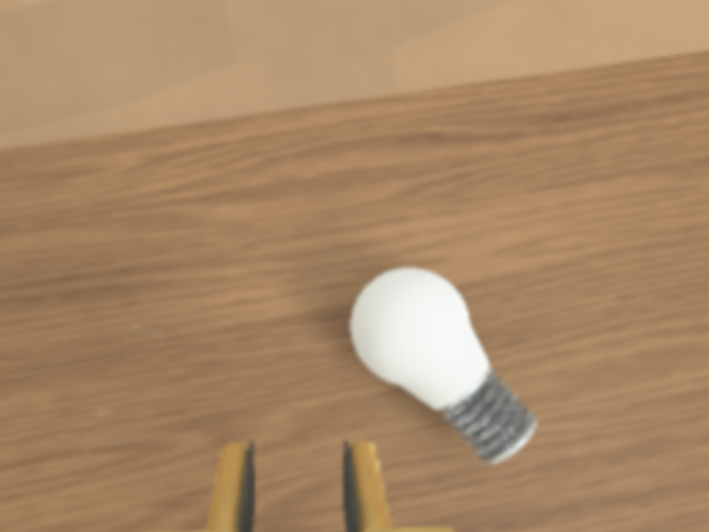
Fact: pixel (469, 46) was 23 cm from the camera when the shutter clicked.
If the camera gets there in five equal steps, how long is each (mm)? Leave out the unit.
46
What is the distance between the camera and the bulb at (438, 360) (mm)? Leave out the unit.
175
